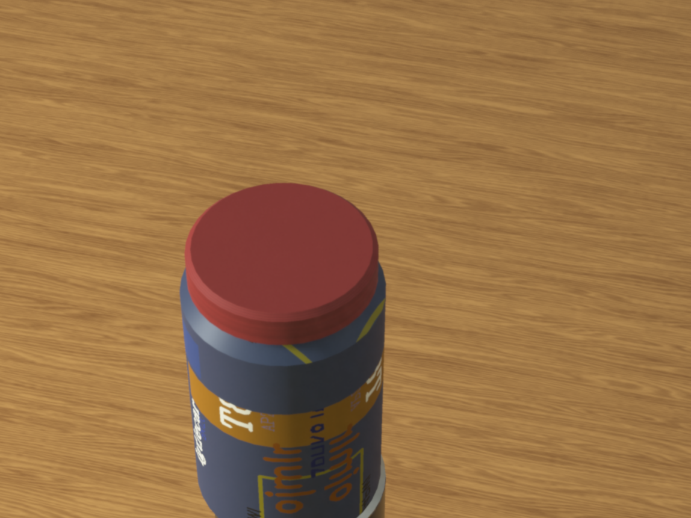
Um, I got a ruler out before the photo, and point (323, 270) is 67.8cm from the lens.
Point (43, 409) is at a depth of 216.8cm.
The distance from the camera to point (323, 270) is 67.8cm.
